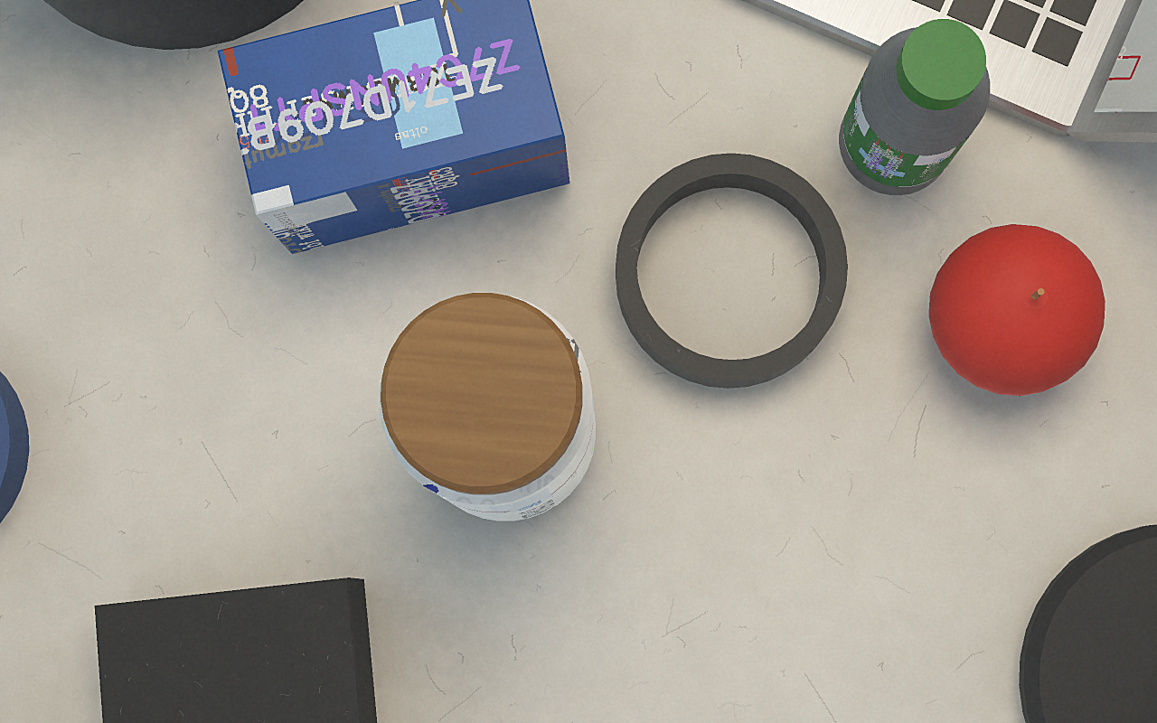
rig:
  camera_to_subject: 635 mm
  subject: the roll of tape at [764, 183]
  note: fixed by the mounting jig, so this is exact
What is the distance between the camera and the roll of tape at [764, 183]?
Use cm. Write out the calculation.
Depth: about 63.5 cm (your figure)
So the depth is 63.5 cm.
